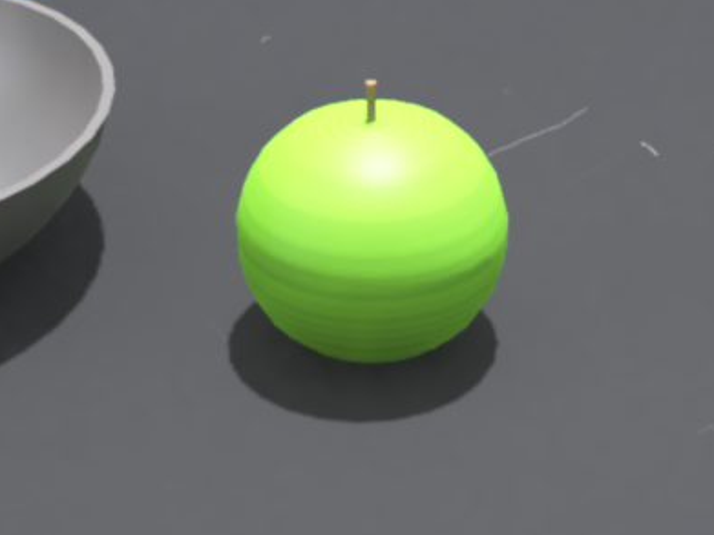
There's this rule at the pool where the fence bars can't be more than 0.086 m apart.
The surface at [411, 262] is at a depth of 0.485 m.
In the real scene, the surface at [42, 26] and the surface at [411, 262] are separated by 0.161 m, point to point.
